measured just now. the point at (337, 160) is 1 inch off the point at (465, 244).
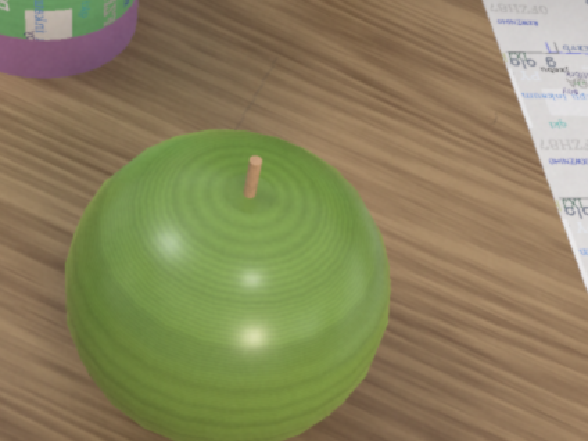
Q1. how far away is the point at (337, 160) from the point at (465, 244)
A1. 1 inch

